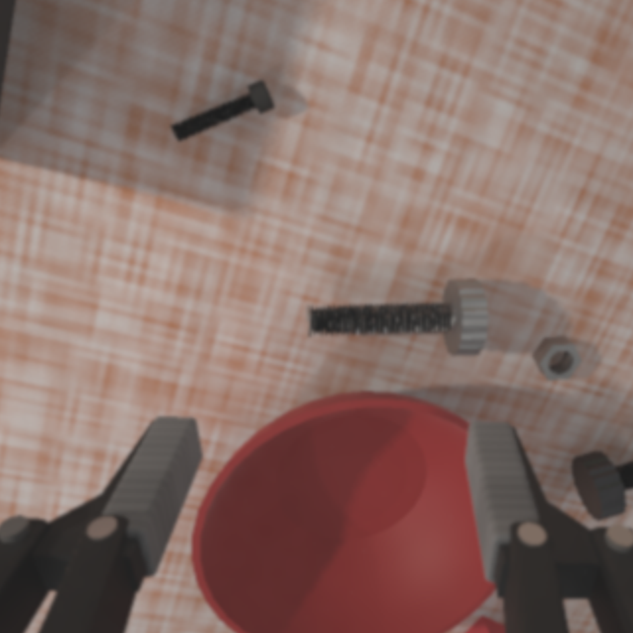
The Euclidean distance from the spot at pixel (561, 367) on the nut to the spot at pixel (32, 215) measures 205 mm.
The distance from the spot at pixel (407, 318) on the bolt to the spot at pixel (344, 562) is 122 mm.
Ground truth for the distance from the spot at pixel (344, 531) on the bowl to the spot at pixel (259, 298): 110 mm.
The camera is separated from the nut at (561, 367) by 223 mm.
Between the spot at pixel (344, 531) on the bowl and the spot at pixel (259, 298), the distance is 110 mm.
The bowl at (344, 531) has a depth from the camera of 246 mm.
